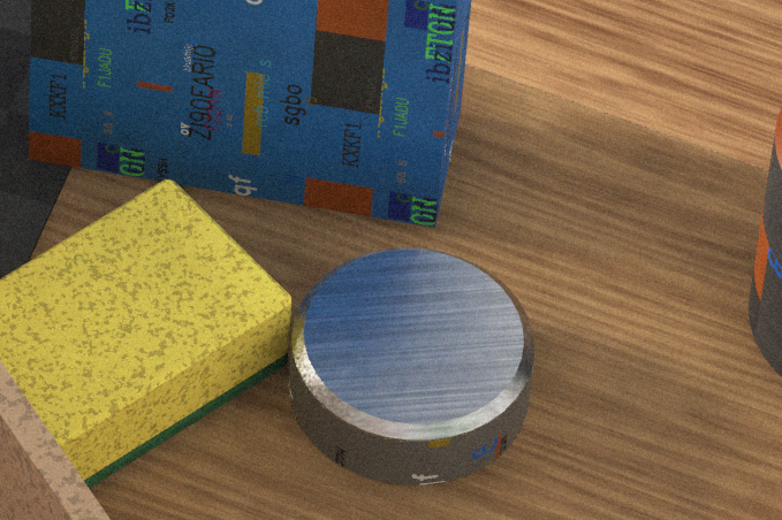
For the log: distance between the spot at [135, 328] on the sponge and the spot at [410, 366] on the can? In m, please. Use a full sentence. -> A string stretched from the spot at [135, 328] on the sponge to the spot at [410, 366] on the can would measure 0.1 m.
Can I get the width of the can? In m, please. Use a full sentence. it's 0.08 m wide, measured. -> The can measures 0.08 m across.
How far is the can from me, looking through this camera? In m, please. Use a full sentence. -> The distance between the lens and the can is 2.21 m.
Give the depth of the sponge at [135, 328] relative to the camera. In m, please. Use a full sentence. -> The camera sees the sponge at [135, 328] at a depth of 2.22 m.
